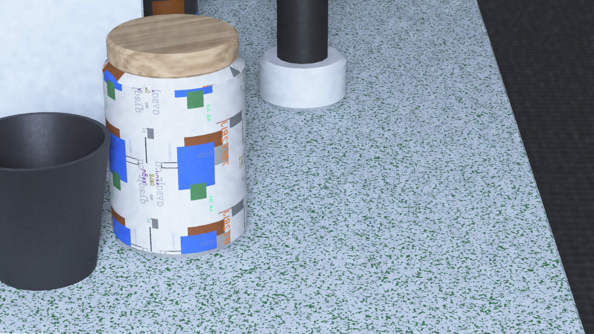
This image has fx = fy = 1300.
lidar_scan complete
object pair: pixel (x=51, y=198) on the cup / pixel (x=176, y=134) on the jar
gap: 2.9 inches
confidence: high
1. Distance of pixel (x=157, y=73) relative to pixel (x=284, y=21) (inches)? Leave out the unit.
9.7
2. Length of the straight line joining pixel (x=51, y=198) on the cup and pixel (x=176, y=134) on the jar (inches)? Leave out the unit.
2.9
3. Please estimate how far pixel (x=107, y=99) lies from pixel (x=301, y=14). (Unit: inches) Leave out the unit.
9.3
